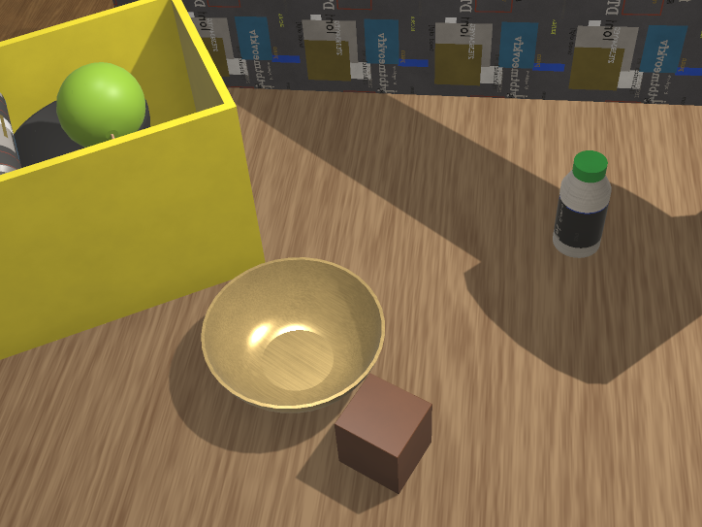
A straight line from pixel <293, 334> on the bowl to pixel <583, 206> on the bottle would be 299 mm long.
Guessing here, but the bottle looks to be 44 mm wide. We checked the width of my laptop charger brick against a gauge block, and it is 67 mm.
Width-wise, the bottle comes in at 45 mm.
